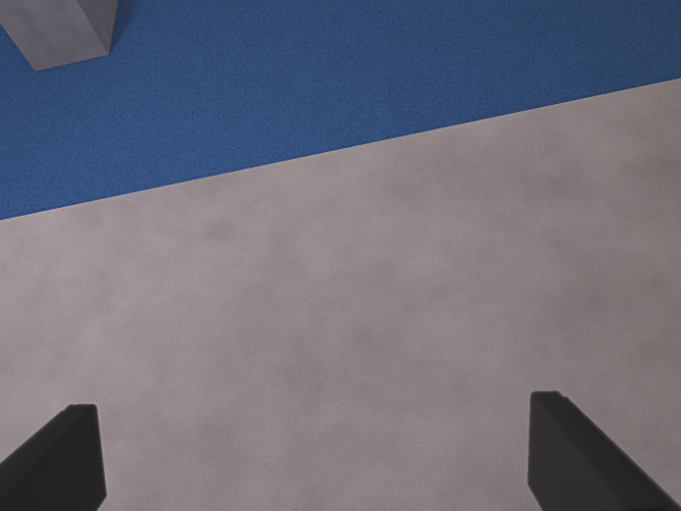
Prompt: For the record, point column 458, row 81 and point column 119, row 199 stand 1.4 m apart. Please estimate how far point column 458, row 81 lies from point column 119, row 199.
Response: 1.4 m

